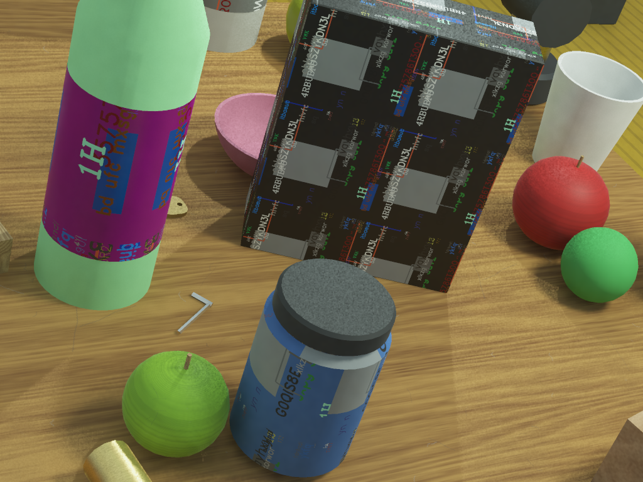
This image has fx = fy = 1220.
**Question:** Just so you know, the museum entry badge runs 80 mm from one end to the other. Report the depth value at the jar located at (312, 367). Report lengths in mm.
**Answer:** 642 mm.

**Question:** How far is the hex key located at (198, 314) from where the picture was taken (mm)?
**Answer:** 785 mm.

